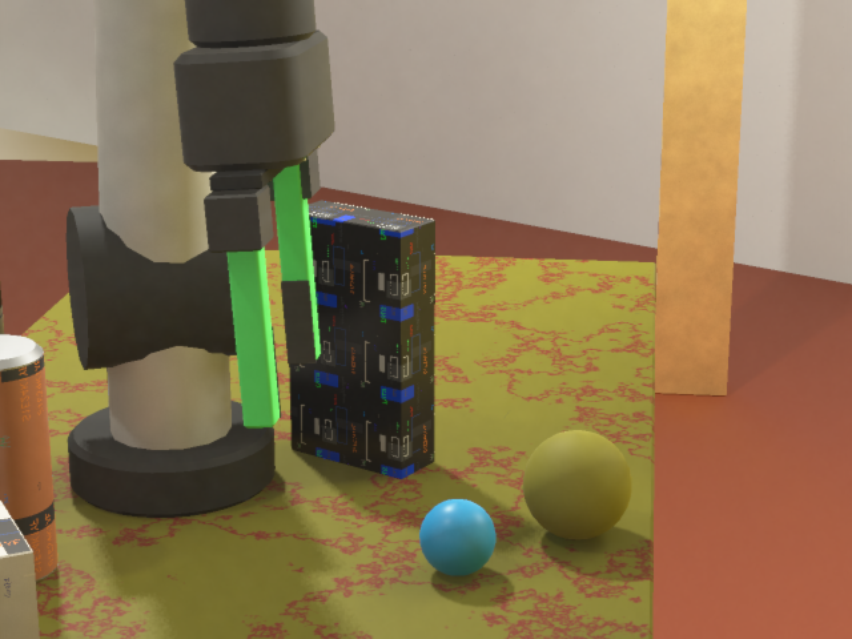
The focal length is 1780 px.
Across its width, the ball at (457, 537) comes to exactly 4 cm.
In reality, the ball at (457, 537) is 4 cm wide.
